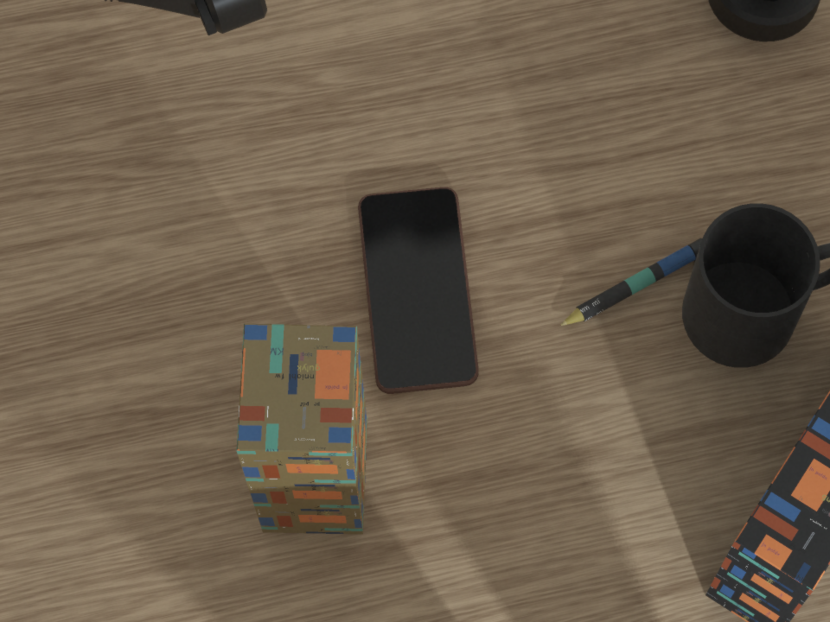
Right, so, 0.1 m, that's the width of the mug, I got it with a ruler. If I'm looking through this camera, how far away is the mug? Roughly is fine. About 1.8 m
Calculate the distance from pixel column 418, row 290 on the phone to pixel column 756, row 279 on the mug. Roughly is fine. About 0.3 m
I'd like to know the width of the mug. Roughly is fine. 0.1 m
